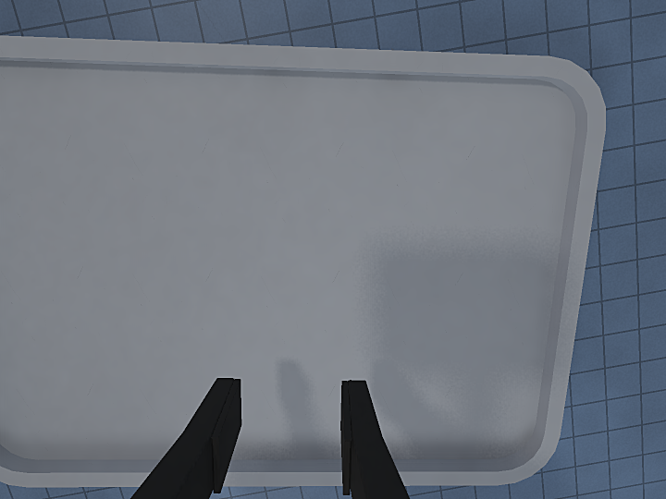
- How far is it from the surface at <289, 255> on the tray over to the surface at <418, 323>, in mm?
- 61 mm
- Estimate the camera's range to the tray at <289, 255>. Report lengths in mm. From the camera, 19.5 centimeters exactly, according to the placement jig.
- 195 mm
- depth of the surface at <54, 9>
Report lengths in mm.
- 174 mm
